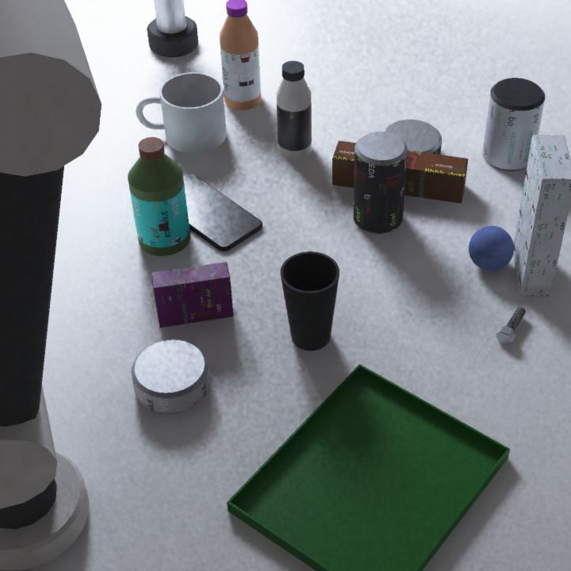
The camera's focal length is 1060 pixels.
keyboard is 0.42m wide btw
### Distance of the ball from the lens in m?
Approx. 1.3m.

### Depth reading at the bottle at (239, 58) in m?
Approx. 1.51m.

